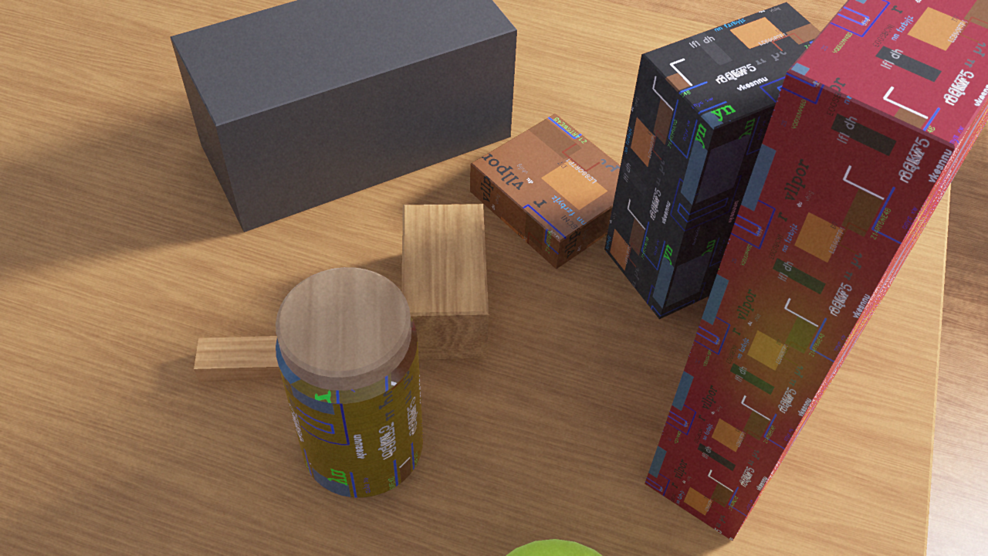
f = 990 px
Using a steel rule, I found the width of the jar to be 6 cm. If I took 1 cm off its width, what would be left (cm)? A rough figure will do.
5 cm
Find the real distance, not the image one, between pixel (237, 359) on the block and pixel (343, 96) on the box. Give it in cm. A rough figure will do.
~16 cm
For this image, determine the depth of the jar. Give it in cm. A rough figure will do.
~42 cm
